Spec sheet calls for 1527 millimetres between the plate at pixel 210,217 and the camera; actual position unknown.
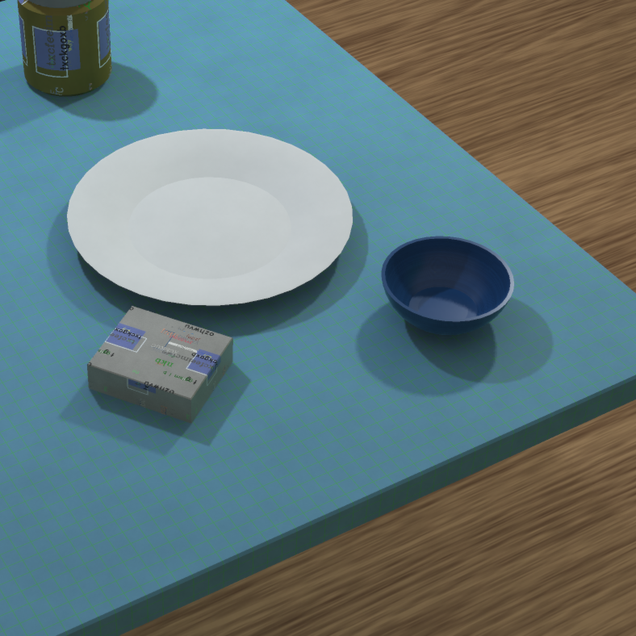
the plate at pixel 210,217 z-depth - 1339 millimetres
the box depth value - 1168 millimetres
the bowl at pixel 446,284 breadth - 104 millimetres
